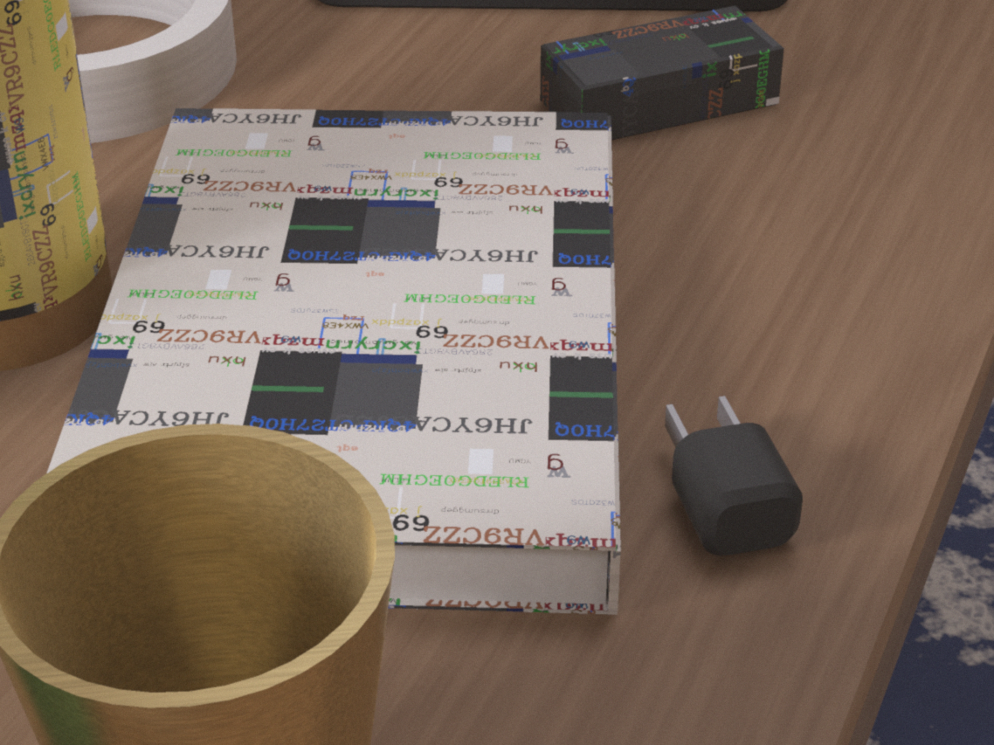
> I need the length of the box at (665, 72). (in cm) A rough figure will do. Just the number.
7
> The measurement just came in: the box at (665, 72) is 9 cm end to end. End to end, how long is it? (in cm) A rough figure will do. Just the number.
9
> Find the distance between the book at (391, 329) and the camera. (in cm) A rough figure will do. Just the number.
55
